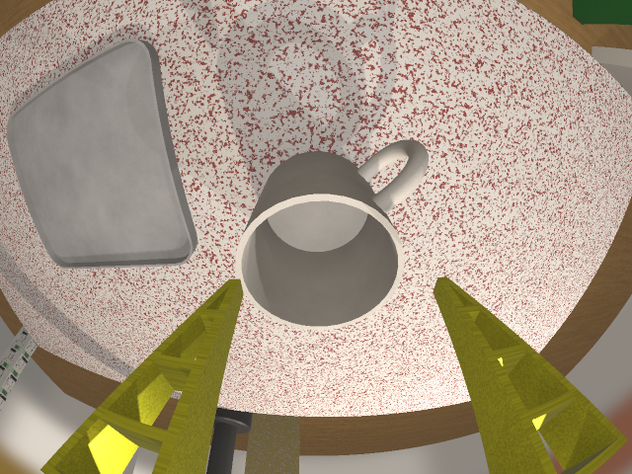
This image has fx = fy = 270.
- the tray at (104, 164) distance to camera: 16.2cm
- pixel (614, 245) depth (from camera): 127.6cm
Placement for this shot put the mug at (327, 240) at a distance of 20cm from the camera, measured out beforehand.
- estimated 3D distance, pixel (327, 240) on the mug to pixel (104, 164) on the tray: 19.2cm
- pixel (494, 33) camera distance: 12cm
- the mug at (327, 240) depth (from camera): 20cm
